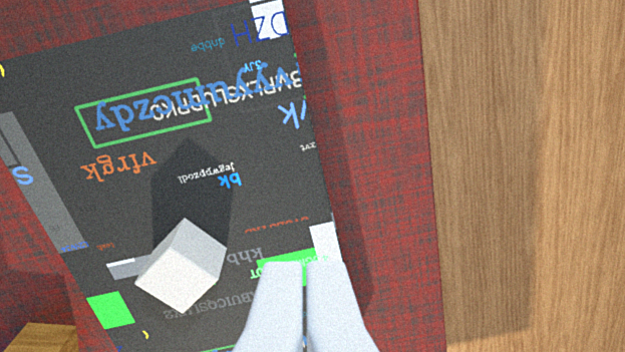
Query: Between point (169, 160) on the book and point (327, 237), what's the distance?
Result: My estimate is 10.6 cm.
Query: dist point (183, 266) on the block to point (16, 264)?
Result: It's about 15.2 cm.
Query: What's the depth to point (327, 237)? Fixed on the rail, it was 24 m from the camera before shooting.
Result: I think there's been a mix-up: it looks like 24 cm, not 24 m.
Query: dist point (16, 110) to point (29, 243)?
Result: Straight line: 10.8 cm.
